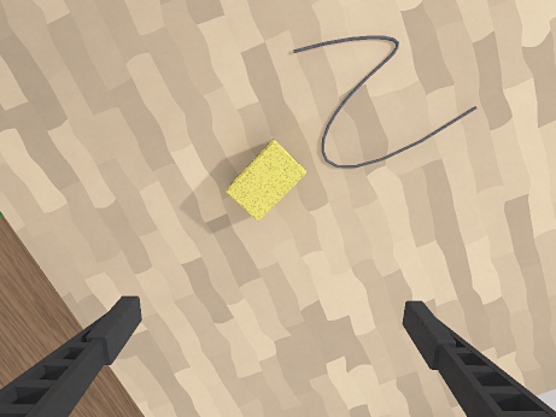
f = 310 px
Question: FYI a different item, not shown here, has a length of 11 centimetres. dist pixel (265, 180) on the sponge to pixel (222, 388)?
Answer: 36.7 centimetres

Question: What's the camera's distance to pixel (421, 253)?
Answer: 45.8 centimetres

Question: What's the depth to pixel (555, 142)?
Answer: 42.2 centimetres

